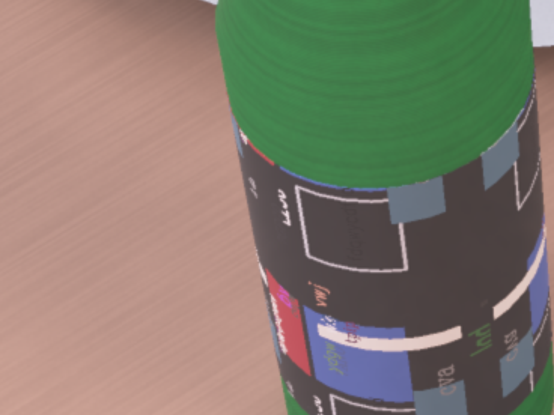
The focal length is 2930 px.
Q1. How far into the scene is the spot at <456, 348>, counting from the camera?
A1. Maybe 0.434m.

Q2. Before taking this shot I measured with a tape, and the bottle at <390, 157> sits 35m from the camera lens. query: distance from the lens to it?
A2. Roughly 0.398m. The 35m figure must have the wrong number or unit.

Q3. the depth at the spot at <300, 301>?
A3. Depth: 0.432m.

